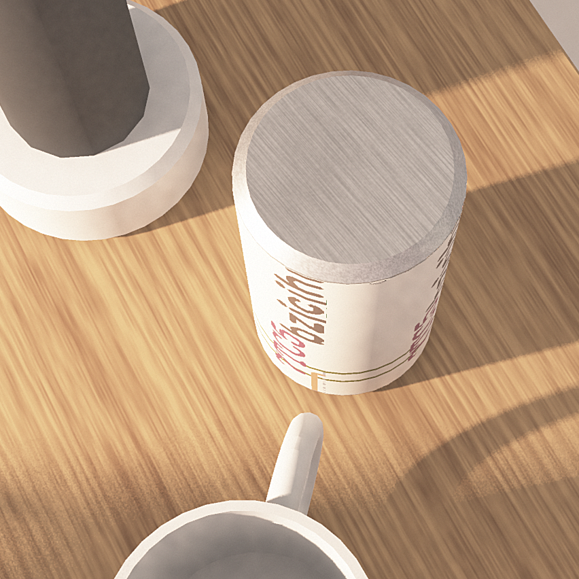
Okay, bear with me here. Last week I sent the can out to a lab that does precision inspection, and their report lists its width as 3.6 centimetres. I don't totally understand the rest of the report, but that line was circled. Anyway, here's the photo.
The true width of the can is 3.6 centimetres.
